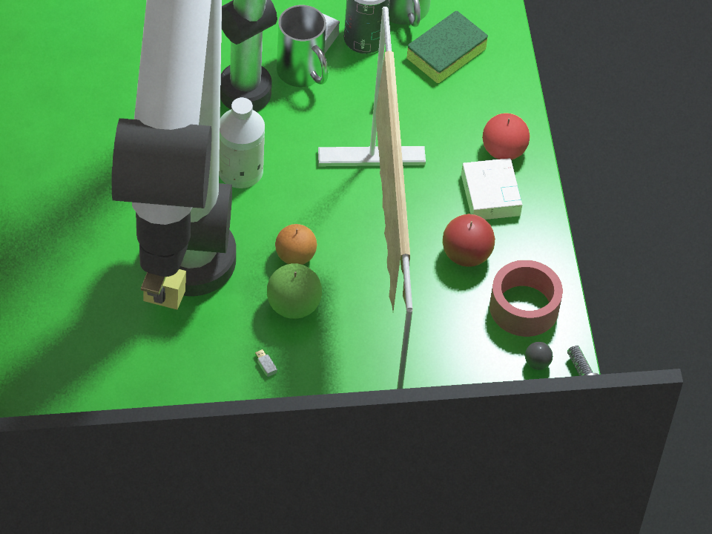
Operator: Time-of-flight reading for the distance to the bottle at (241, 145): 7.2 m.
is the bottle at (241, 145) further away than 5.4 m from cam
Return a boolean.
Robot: true
